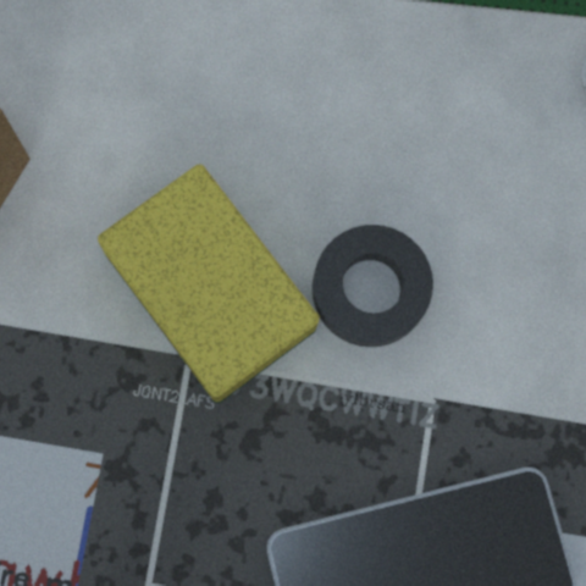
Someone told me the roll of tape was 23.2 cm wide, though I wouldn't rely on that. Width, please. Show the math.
Distance from the camera ≈ 70.7 cm
Edges: (328, 328), (415, 242)
Size in pixels = √((415 − 328)² + (328 − 242)²) = 122 px
Focal length ≈ 1340 px
Actual size = distance from the camera × size in pixels / focal length = 70.7 × 122 / 1340 = 6.4 cm
